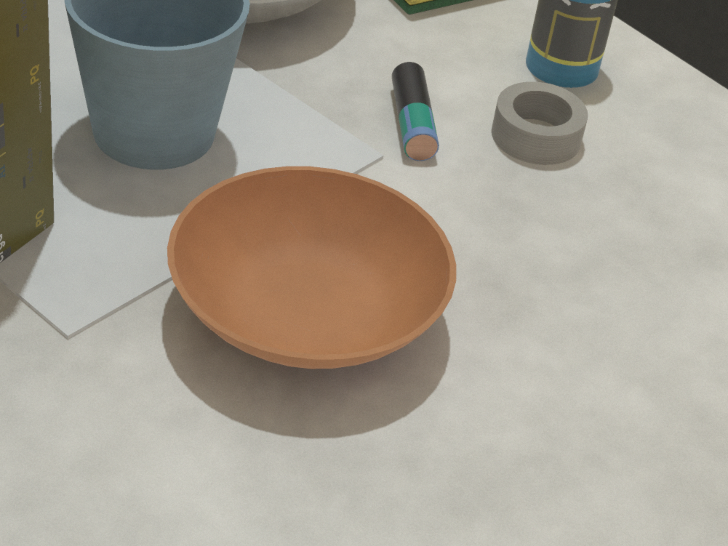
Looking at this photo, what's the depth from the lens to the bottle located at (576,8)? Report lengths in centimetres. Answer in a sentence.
The bottle located at (576,8) sits about 83.2 cm away.
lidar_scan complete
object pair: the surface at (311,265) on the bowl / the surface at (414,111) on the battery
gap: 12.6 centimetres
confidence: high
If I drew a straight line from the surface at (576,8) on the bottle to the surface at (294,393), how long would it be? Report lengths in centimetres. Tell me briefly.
Straight line: 29.6 cm.
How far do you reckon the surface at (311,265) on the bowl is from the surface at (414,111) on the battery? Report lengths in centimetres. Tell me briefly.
12.6 cm, as you mentioned.
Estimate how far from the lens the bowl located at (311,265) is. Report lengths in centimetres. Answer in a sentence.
The depth is 72.4 cm.
